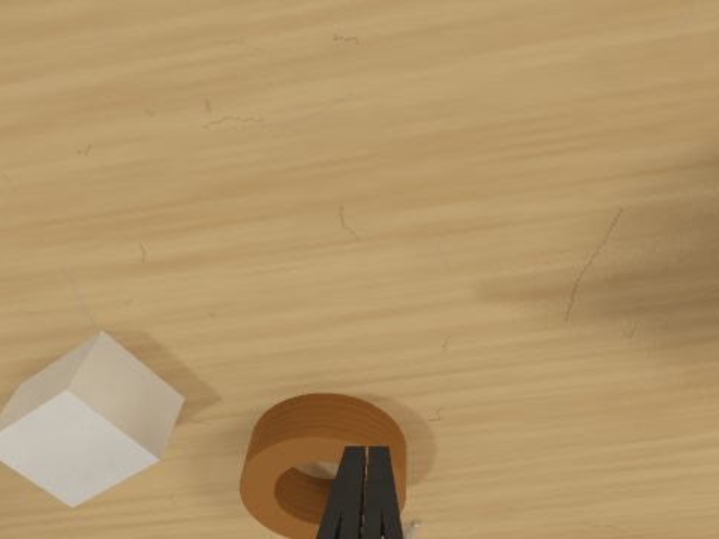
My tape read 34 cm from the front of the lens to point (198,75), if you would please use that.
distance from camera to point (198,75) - 34 cm
